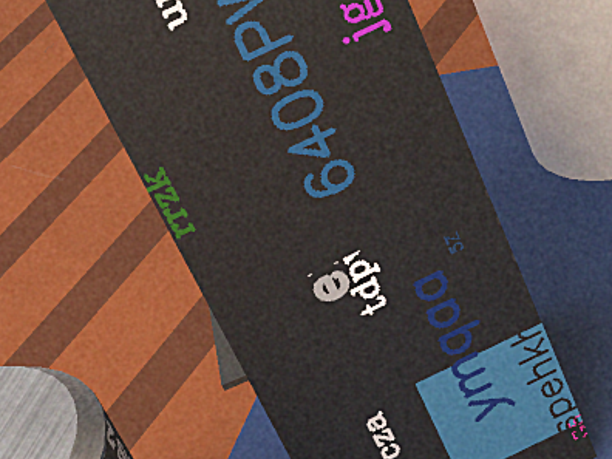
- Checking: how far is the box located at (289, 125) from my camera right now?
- 385 mm.
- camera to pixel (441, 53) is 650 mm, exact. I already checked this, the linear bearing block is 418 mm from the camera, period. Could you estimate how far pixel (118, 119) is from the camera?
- 379 mm.
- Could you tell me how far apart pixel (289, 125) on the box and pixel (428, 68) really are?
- 33 mm.
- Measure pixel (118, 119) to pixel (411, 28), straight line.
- 65 mm.
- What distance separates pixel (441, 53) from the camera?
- 650 mm.
